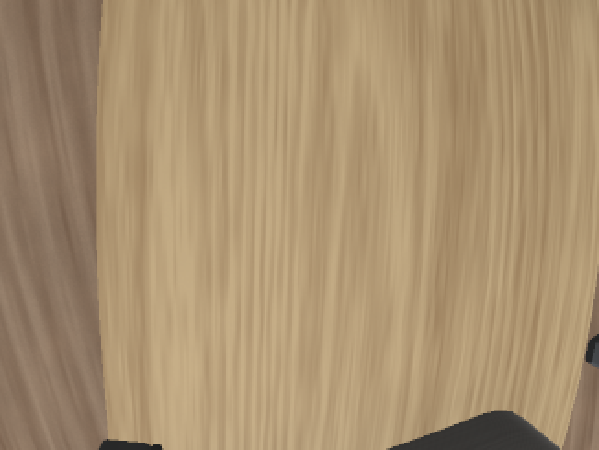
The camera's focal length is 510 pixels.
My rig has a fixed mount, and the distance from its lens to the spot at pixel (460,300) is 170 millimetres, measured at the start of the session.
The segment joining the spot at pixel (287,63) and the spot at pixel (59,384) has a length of 129 millimetres.
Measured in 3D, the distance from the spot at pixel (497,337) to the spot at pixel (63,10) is 187 millimetres.
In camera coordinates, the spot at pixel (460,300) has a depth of 170 millimetres.
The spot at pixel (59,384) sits 149 millimetres from the camera.
